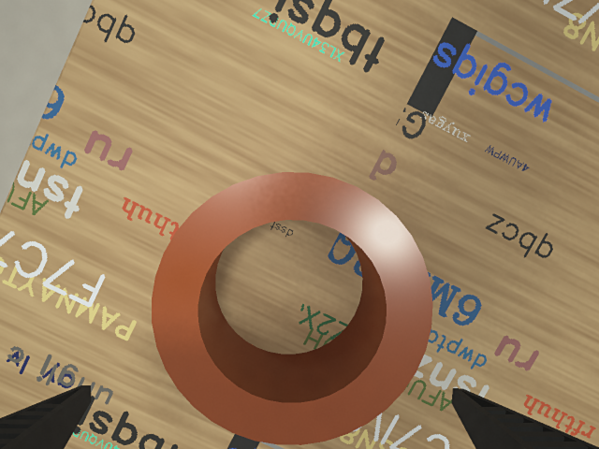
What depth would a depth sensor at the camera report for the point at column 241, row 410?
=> About 17 cm from the camera.
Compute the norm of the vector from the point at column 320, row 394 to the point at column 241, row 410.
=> My estimate is 3 cm.
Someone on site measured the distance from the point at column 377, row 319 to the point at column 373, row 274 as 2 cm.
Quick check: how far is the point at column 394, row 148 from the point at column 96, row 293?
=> Straight line: 17 cm.
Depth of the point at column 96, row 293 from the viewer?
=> 22 cm from the camera.
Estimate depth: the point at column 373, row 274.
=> 19 cm from the camera.
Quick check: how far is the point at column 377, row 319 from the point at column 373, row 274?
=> 2 cm
